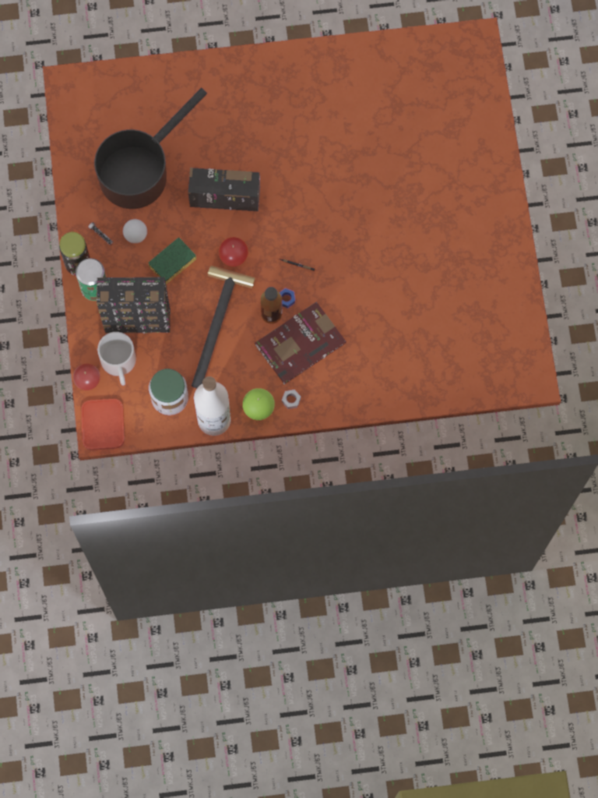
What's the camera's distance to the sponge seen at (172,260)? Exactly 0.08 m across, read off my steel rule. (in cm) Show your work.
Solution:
True size ≈ 8.0 cm (from the question)
Endpoints: (163, 250), (181, 271)
Size in pixels = √((181 - 163)² + (271 - 250)²) = 28 px
Focal length ≈ 1940 px
Depth = focal length × true size / size in pixels = 1940 × 8.0 / 28 = 554.3 cm
